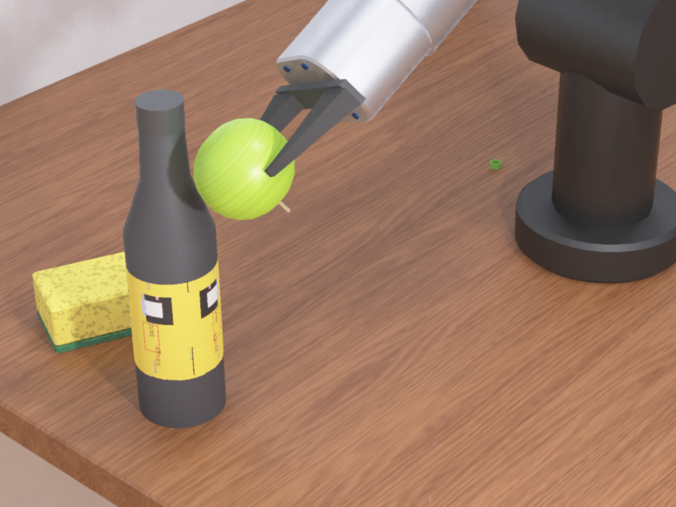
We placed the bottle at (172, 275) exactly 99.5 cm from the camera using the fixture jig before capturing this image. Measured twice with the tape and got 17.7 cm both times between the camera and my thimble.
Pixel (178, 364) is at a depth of 103.1 cm.
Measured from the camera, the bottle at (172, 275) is 99.5 cm away.
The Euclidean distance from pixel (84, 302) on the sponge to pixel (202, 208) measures 16.9 cm.
